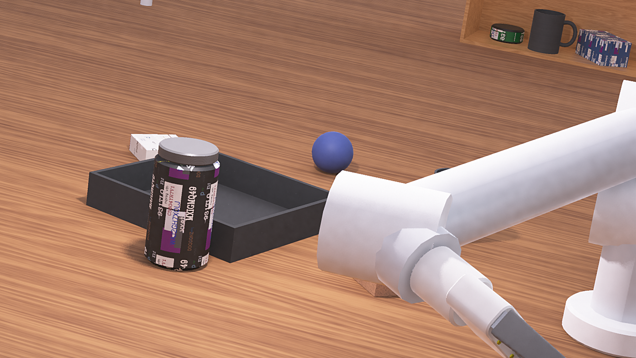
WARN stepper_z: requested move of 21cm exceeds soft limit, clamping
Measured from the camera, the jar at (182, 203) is 170cm away.
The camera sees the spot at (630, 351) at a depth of 165cm.
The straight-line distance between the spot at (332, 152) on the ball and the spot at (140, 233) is 45cm.
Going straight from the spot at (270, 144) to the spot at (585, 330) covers 81cm.
